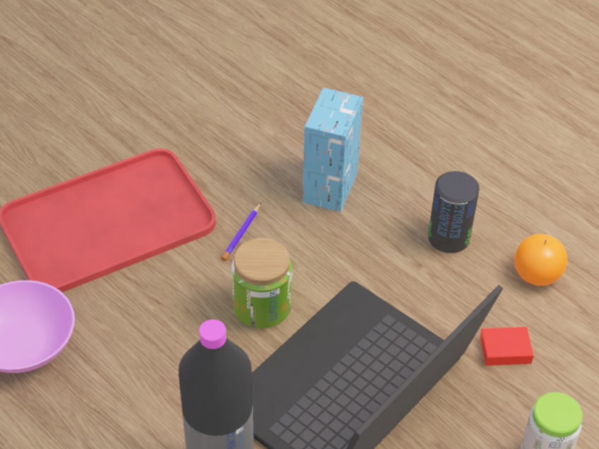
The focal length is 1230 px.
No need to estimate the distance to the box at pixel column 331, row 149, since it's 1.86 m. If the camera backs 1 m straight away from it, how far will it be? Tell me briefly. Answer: That would be 2.86 m.
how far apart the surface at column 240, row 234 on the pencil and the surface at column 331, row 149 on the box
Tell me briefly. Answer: Straight line: 0.2 m.
